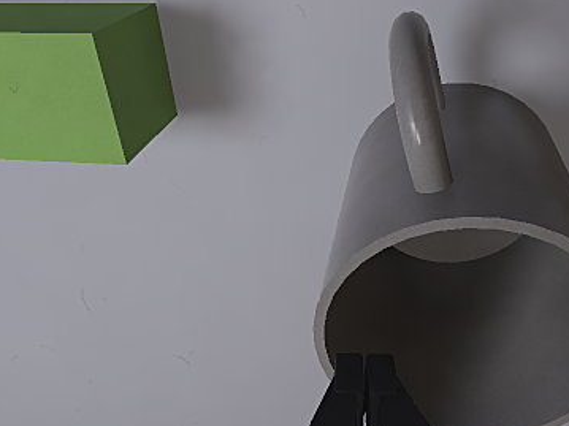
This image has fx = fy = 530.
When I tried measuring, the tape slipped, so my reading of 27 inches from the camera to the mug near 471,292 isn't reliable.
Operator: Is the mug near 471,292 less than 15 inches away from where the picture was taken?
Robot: Yes.
